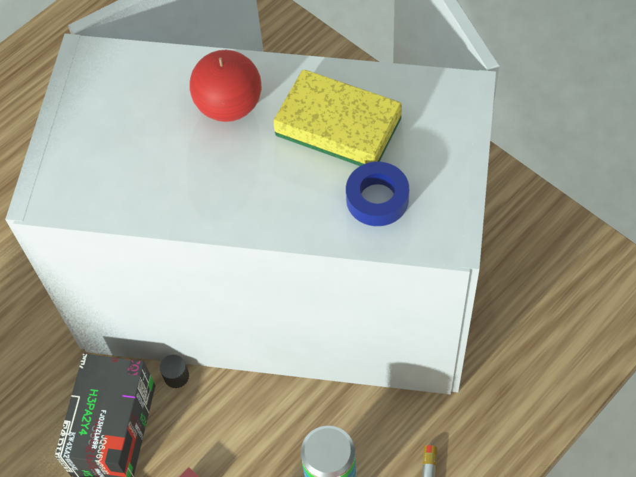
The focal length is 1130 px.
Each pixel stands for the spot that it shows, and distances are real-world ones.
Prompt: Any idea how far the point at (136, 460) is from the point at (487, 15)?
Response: around 139.9 centimeters

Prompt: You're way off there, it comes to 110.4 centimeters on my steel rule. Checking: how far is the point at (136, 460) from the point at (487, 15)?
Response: 110.4 centimeters

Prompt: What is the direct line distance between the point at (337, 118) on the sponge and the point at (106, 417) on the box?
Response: around 32.2 centimeters

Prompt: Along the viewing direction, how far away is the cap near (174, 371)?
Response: around 99.3 centimeters

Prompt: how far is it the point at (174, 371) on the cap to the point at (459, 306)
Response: around 28.6 centimeters

